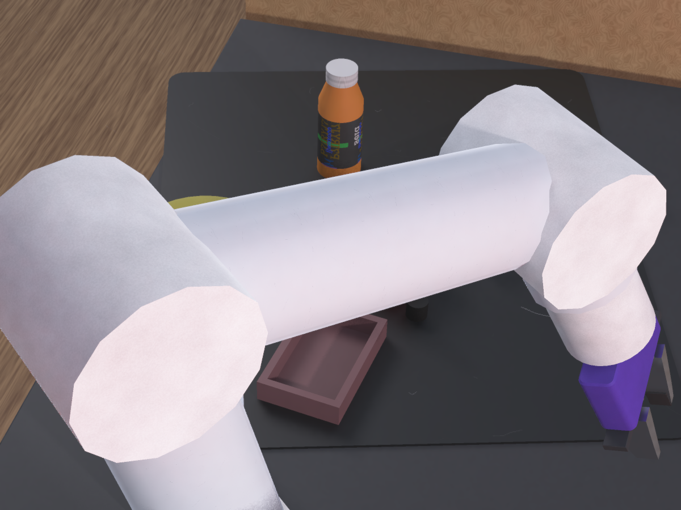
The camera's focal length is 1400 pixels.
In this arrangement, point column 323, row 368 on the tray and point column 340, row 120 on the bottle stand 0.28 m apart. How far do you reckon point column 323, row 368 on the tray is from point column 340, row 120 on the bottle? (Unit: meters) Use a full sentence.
A straight line from point column 323, row 368 on the tray to point column 340, row 120 on the bottle would be 0.28 m long.
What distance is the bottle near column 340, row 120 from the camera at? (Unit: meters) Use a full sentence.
The range from the camera to the bottle near column 340, row 120 is 1.39 m.
